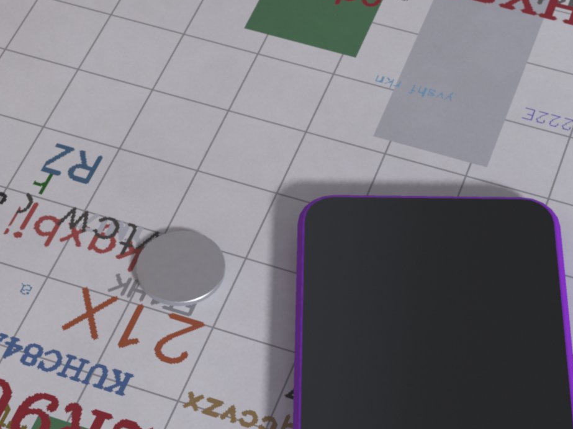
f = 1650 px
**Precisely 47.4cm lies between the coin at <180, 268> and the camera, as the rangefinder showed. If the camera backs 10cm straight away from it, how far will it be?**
57.4cm

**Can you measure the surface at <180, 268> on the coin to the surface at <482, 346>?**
~9cm

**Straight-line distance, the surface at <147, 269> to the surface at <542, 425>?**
~12.1cm

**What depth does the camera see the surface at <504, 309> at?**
~45.7cm

